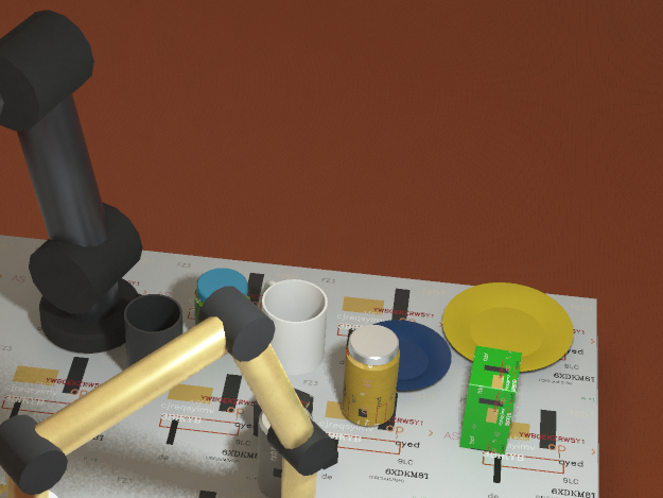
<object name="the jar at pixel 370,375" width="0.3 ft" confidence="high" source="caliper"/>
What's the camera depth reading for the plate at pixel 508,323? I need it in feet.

The camera is 9.8 ft from the plate at pixel 508,323.

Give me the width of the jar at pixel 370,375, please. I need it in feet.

0.3 ft, going by the figure you gave.

